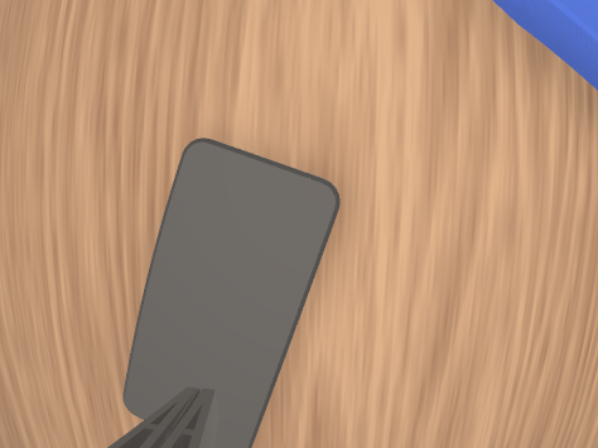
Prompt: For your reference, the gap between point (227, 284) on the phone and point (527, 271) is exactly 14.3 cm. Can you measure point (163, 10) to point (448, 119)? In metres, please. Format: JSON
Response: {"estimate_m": 0.146}

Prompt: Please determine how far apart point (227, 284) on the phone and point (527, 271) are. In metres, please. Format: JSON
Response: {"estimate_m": 0.143}

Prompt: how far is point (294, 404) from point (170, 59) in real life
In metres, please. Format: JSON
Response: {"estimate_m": 0.179}

